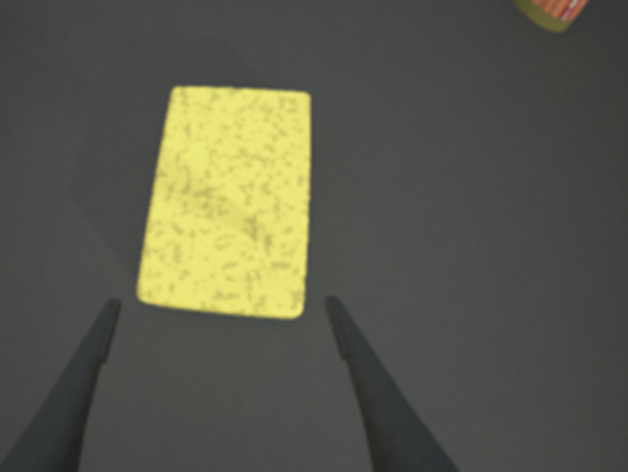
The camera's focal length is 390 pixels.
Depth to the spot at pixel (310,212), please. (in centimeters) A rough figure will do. Depth: 19 centimetres.
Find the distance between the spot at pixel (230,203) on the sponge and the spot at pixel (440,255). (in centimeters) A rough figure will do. They're about 11 centimetres apart.
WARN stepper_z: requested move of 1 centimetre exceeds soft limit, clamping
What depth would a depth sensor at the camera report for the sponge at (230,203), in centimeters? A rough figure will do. 15 centimetres, roughly.
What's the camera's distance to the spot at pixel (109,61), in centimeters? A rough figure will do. Estimated at 20 centimetres.
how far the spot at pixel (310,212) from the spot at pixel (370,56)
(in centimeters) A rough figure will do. Around 11 centimetres, point to point.
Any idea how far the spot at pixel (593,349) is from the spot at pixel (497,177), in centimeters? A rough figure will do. Roughly 12 centimetres in a straight line.
